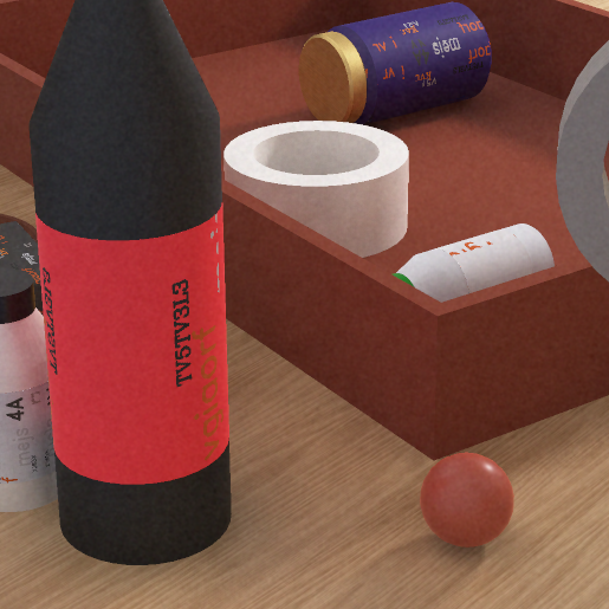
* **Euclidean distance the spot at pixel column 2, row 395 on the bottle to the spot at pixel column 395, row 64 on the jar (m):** 0.518
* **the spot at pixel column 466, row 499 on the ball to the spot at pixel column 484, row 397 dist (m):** 0.1
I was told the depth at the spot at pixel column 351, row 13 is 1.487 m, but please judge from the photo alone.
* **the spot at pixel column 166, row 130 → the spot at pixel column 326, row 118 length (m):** 0.551
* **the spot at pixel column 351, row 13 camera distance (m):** 1.424
